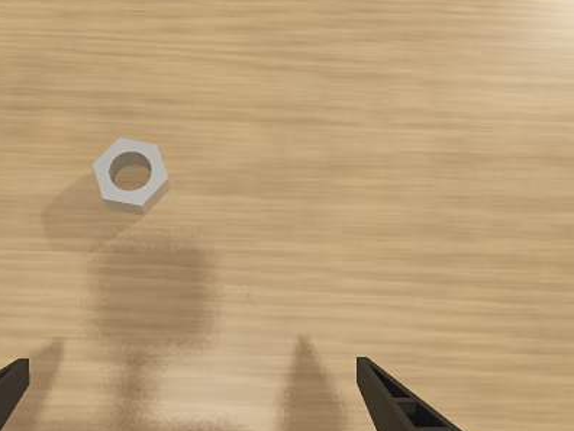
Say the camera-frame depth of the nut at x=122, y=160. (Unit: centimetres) 25
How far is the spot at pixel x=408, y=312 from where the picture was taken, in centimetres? 26.3
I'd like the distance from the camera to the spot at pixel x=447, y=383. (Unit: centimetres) 25.7
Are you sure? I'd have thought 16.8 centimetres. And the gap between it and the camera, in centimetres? 25.7
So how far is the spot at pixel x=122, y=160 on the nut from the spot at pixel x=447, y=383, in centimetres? 18.6
